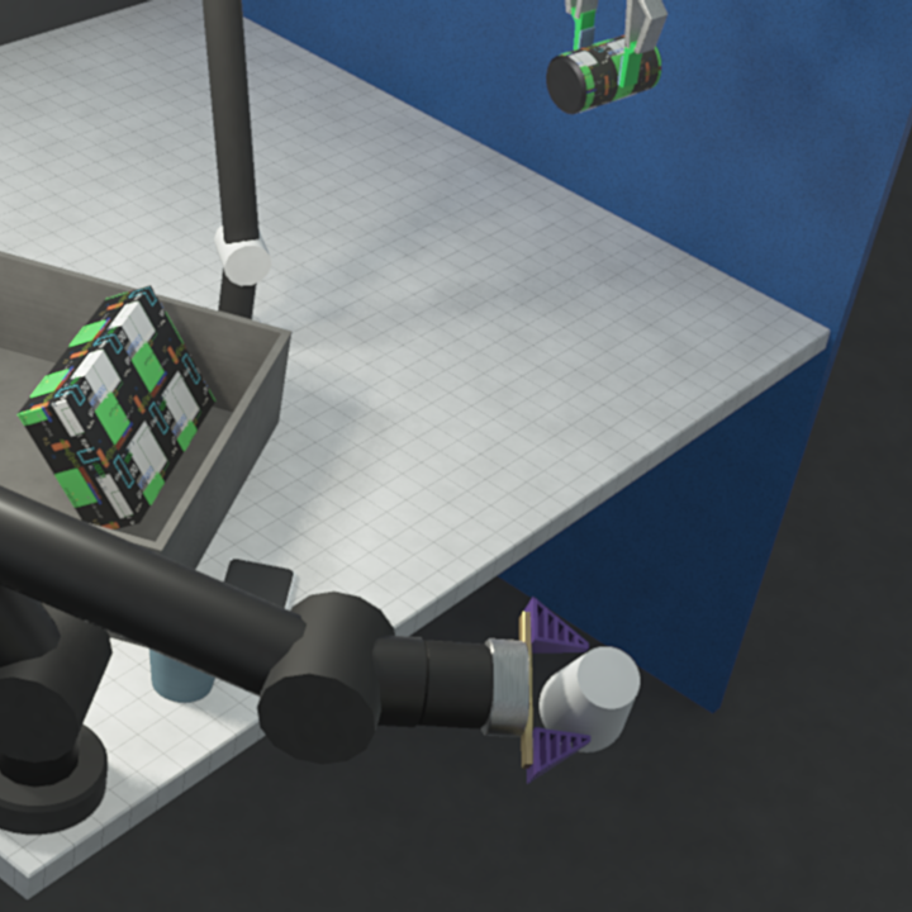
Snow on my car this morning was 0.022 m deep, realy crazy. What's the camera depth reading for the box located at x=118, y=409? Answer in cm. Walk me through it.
Physical span ~ 15.9 cm
Edge pixels: (60, 359), (181, 452)
Apparent span = sqrt((181 - 60)**2 + (452 - 359)**2) = 153 px
Focal length ~ 2050 px
Depth = focal length * physical span / apparent span = 2050 * 15.9 / 153 = 213.0 cm
